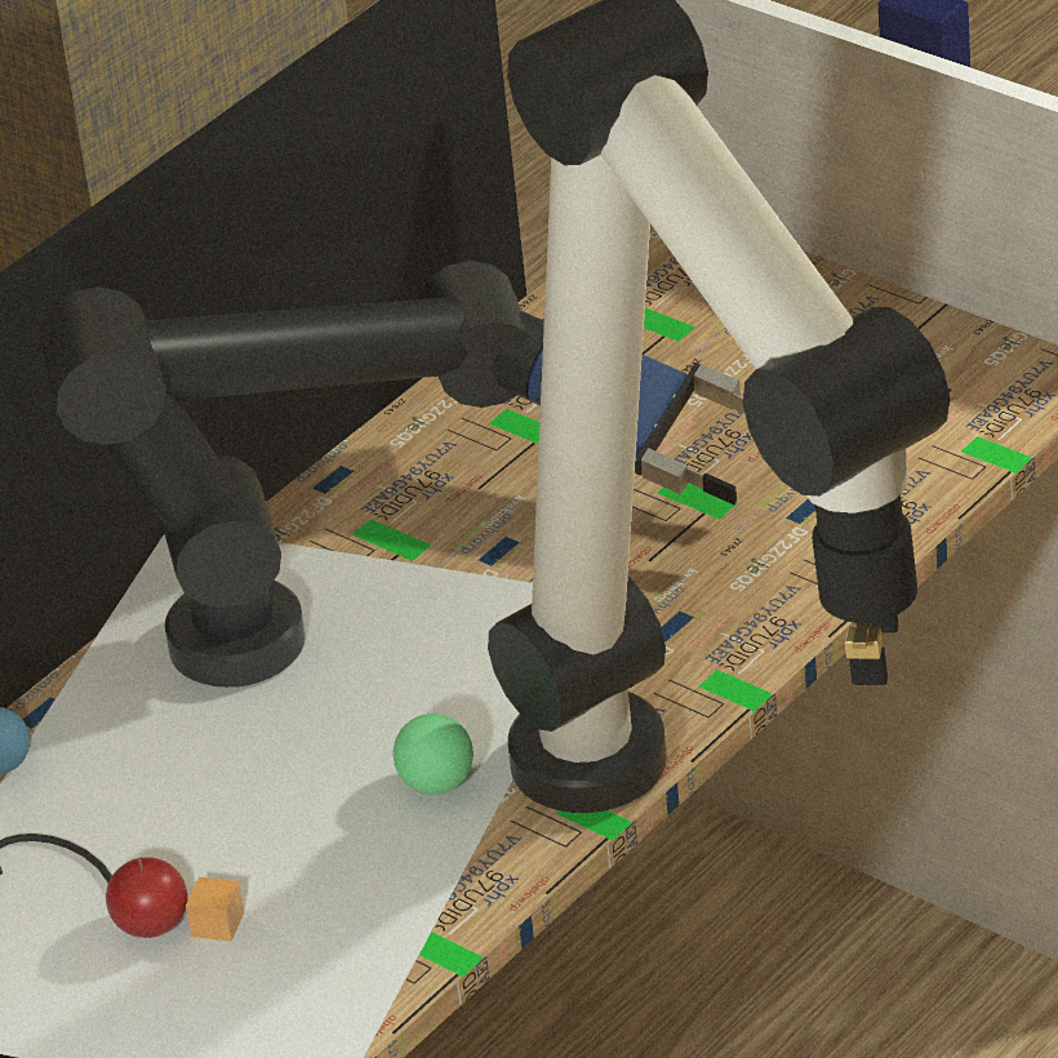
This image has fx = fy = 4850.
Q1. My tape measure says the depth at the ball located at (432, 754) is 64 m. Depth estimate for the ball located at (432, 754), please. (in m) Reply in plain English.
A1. It looks closer to 3.97 m, so I'd double-check that 64 m.

